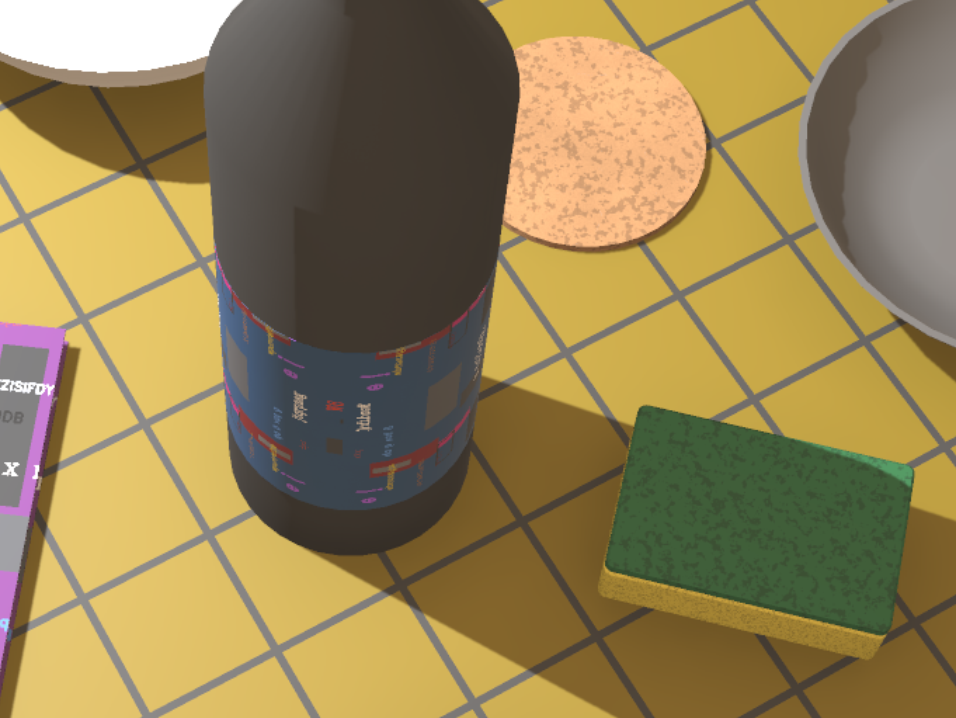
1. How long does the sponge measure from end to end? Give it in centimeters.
9.9 cm
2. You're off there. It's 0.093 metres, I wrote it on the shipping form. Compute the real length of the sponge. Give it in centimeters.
9.3 cm
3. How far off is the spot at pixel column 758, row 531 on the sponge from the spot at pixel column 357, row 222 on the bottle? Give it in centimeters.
23.1 cm
